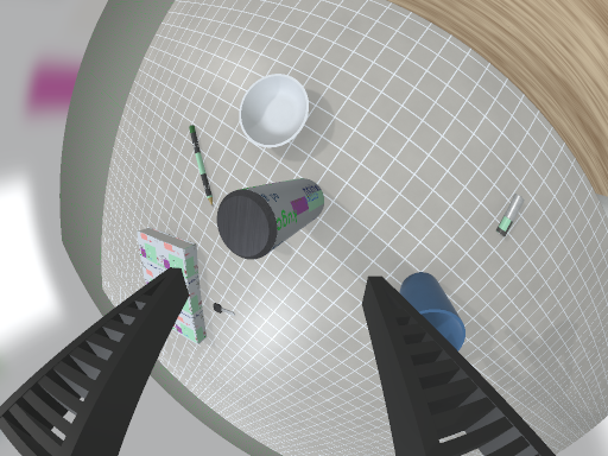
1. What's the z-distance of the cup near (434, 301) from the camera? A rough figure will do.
0.18 meters.
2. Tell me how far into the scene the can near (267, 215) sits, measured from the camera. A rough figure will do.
0.16 meters.
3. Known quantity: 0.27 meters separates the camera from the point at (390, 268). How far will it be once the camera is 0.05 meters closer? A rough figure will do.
0.22 meters.
